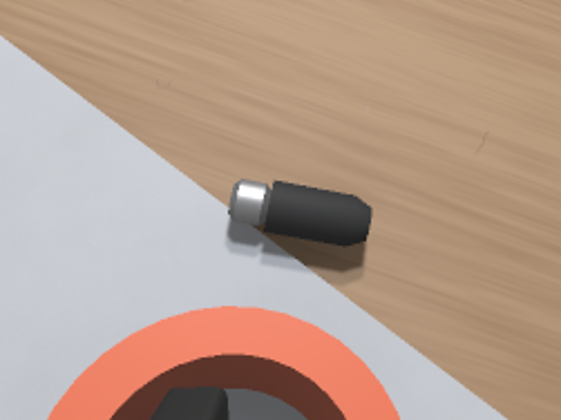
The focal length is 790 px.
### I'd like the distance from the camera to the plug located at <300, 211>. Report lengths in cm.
28.8 centimetres

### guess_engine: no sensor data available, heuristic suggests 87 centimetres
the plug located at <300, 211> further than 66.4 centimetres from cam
no

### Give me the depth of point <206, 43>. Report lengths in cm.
34 centimetres

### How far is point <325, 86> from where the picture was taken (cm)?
33.6 centimetres

